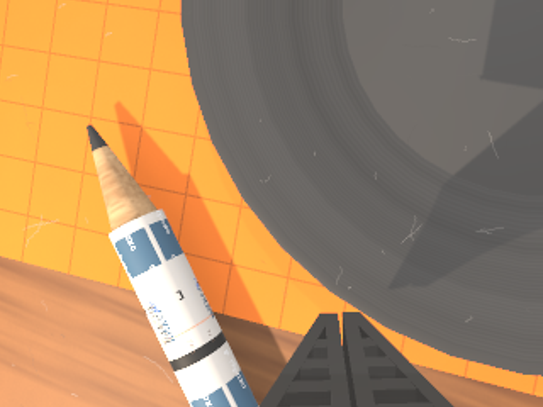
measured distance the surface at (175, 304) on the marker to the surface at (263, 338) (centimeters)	3
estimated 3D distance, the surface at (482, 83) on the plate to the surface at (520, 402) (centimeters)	10
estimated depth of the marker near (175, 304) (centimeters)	17
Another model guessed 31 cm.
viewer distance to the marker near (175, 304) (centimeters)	17
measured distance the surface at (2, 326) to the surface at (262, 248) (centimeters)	11
